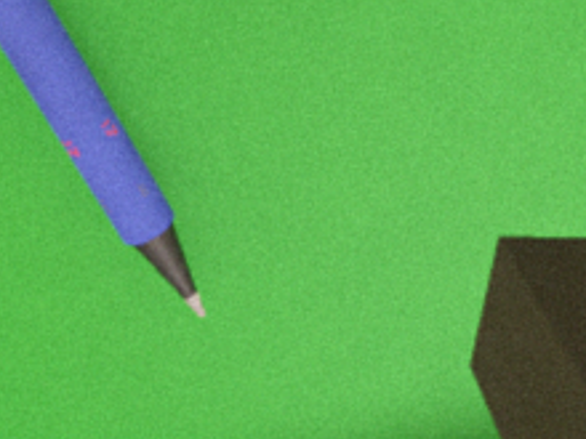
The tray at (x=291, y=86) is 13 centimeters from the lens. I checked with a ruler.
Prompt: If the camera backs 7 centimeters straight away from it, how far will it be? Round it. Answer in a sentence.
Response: Going by the figure you gave, it's 20 centimeters.

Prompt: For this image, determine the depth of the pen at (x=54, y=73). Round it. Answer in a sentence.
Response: That's 12 centimeters.

